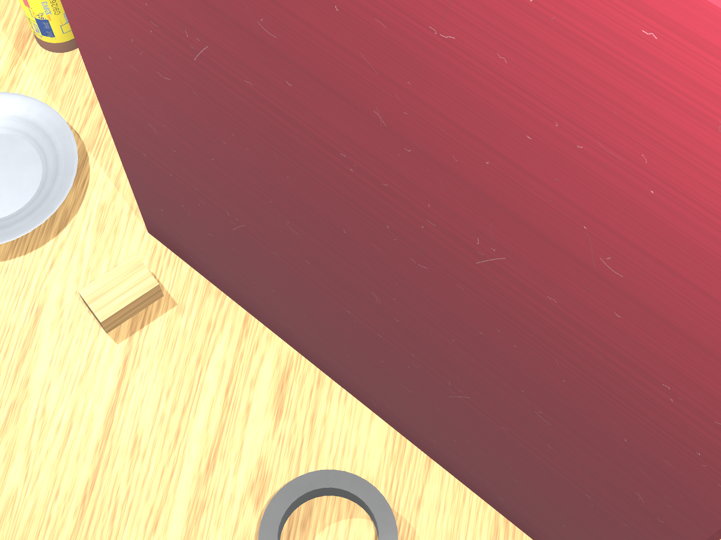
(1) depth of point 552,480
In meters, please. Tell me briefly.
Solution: The depth is 0.699 metres.
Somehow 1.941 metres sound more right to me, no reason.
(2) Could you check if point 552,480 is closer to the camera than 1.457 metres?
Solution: Yes
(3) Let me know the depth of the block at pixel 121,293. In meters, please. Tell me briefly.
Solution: The depth is 0.895 metres.
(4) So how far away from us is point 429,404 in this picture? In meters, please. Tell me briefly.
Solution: Roughly 0.758 metres.
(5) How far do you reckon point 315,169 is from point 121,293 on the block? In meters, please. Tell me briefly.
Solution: Roughly 0.356 metres in a straight line.
